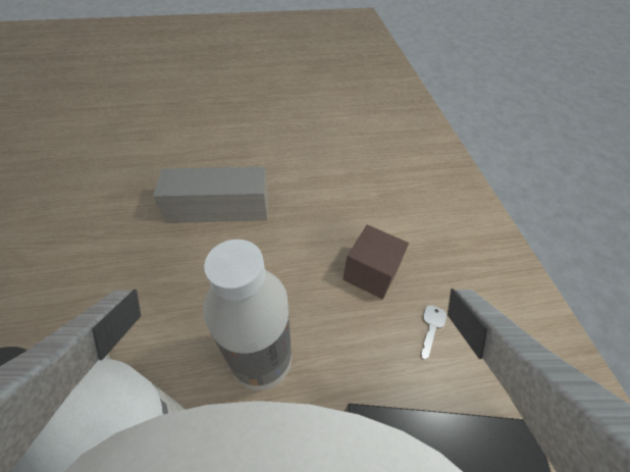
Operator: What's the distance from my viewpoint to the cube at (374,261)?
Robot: 31.1 cm.
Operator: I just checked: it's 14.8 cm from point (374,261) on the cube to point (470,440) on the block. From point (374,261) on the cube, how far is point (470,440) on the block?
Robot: 14.8 cm.
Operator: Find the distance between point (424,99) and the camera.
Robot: 55.6 cm.
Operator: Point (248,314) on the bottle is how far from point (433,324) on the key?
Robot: 19.9 cm.
